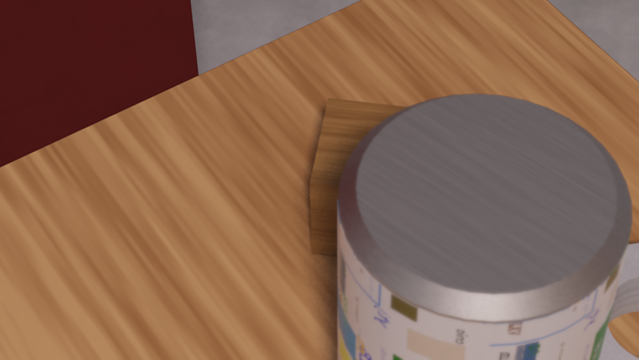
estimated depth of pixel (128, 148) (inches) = 19.3
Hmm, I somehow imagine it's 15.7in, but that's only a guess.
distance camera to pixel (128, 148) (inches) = 19.3
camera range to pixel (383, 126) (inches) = 13
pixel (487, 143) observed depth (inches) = 12.9
